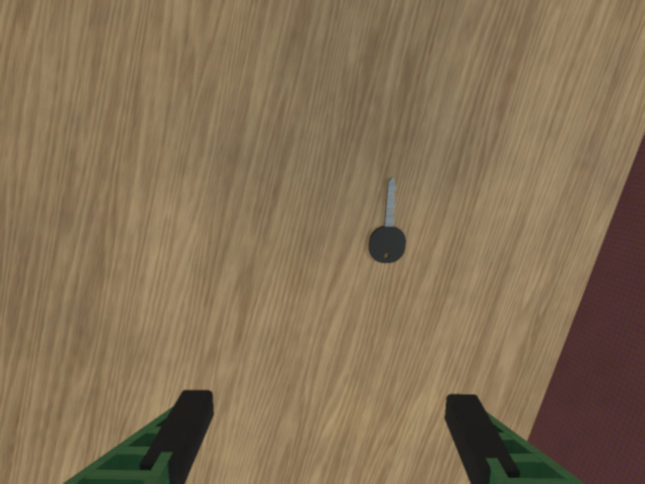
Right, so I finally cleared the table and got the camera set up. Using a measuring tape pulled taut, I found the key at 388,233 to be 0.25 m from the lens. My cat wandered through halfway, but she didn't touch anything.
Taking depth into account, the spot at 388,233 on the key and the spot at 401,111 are 0.068 m apart.
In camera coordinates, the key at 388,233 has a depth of 0.25 m.
